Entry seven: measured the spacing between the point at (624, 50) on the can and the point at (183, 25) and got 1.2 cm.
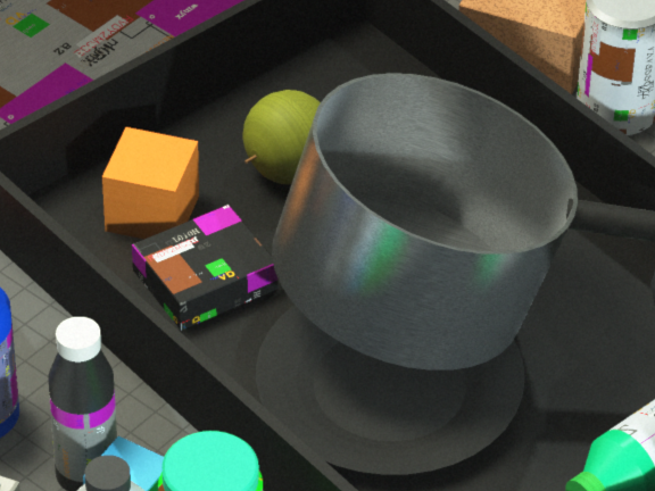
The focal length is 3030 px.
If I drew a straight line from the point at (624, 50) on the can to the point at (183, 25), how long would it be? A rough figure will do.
1.2 cm can't be right. It looks like about 1.2 m.

